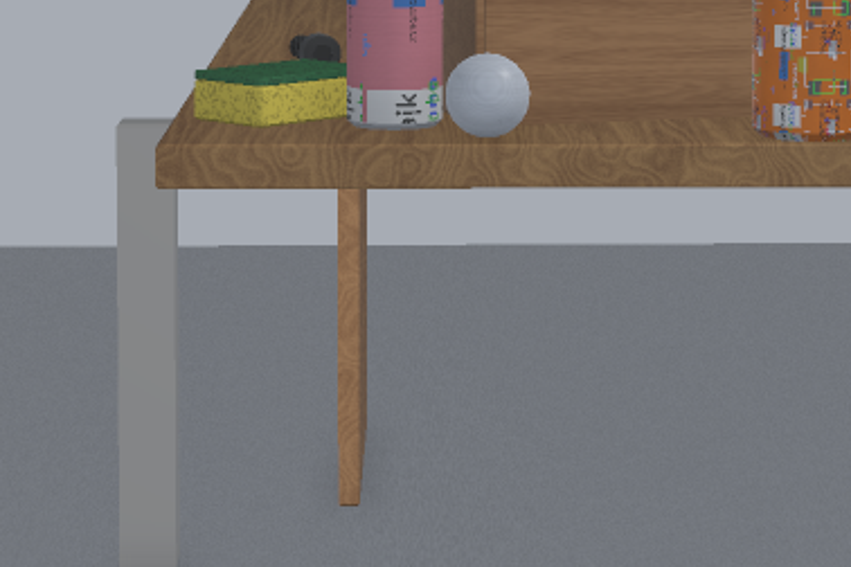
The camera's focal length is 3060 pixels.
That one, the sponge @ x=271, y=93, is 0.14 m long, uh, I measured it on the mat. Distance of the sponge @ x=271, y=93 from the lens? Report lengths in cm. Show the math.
Physical span ~ 14.0 cm (as stated)
Opposite edges: (195, 102), (345, 86)
Span in pixels = sqrt((345 - 195)**2 + (102 - 86)**2) = 151 px
Depth = focal length * physical span / span in pixels = 3060 * 14.0 / 151 = 283.7 cm
